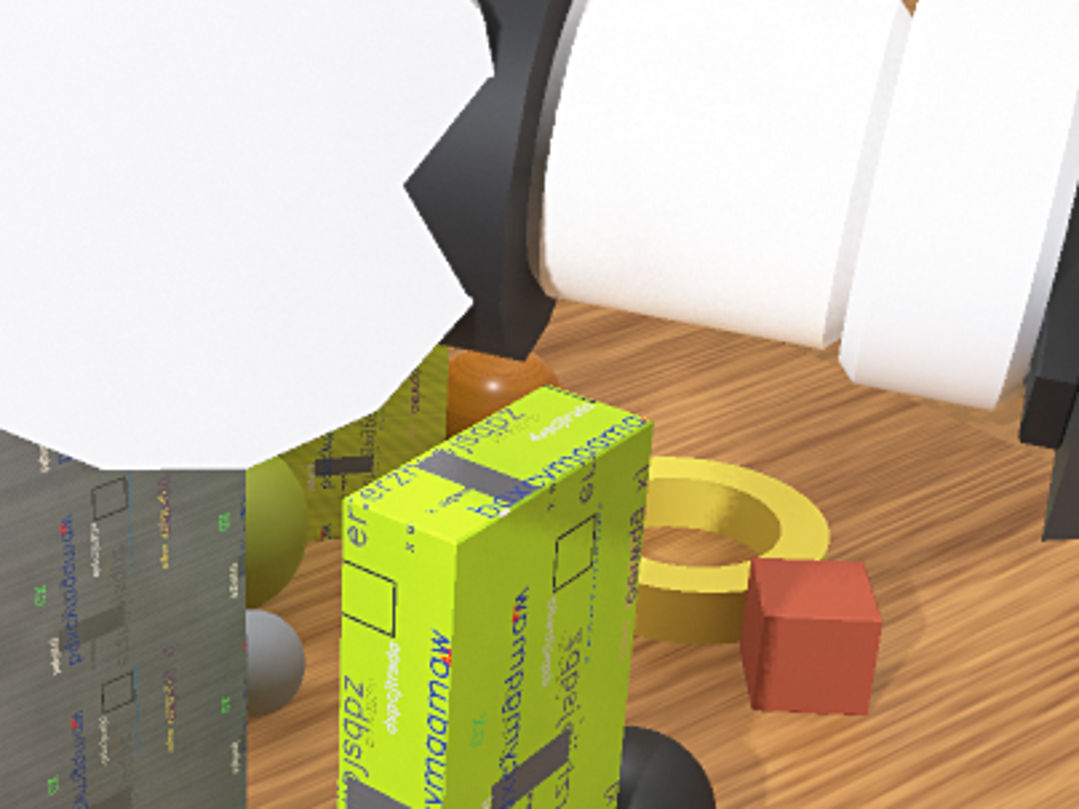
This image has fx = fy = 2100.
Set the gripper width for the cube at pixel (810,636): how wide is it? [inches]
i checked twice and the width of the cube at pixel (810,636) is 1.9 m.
It looks closer to 1.9 inches, so I'd double-check that 1.9 m.
